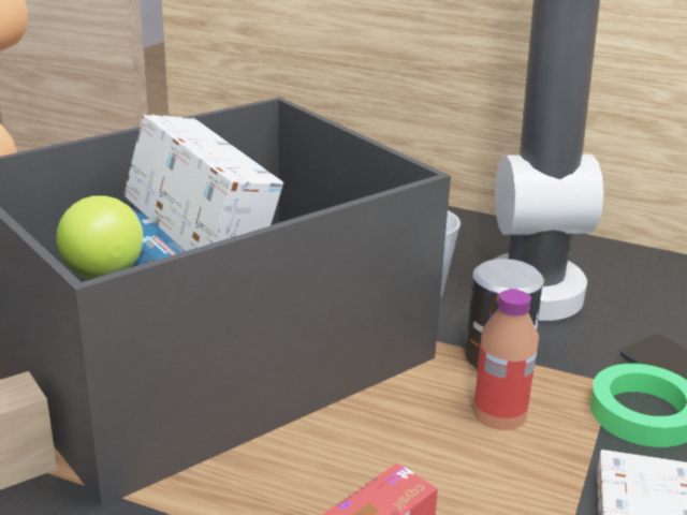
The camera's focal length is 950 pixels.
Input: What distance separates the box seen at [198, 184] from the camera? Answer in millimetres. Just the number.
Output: 912
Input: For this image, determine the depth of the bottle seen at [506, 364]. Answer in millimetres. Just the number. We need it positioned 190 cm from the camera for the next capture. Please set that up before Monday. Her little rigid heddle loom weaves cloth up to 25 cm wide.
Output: 911
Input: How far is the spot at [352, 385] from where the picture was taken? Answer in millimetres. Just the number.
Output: 986
